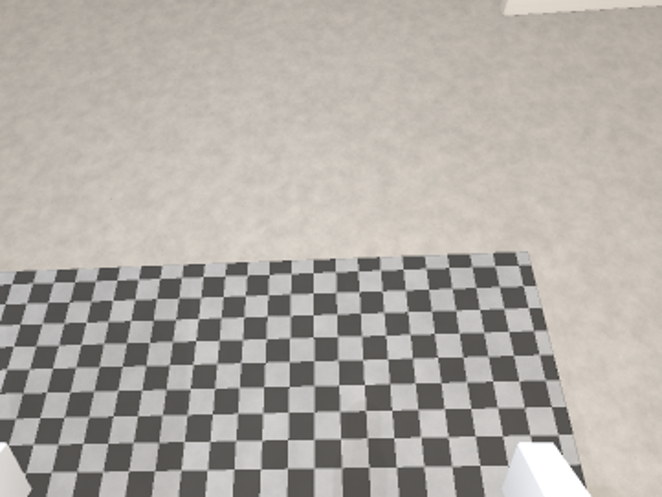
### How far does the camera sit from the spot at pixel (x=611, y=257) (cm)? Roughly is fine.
roughly 140 centimetres

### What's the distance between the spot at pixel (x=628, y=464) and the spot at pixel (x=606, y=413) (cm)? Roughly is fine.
roughly 14 centimetres

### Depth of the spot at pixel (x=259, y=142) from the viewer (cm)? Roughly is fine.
roughly 171 centimetres

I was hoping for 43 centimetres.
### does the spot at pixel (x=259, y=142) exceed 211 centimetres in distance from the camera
no

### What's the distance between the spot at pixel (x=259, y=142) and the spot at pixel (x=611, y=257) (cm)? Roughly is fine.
roughly 136 centimetres

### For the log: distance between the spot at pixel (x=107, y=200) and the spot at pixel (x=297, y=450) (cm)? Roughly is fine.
roughly 149 centimetres

